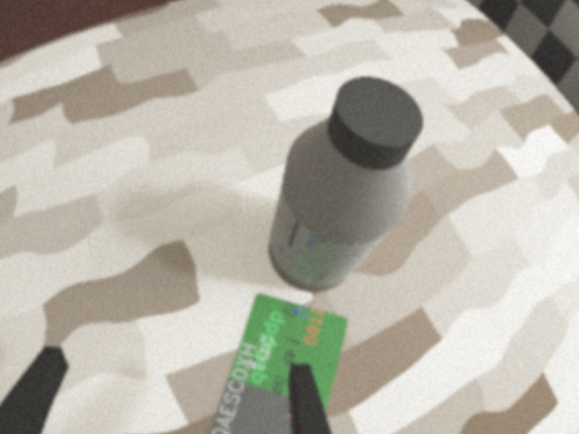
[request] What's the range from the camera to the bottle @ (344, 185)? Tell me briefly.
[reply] Measured from the camera, the bottle @ (344, 185) is 127mm away.
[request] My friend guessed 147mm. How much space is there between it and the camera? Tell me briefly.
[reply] The z-distance from the camera to the bottle @ (344, 185) is 127mm.
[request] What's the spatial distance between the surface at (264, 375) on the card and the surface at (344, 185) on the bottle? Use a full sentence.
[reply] A string stretched from the surface at (264, 375) on the card to the surface at (344, 185) on the bottle would measure 115mm.
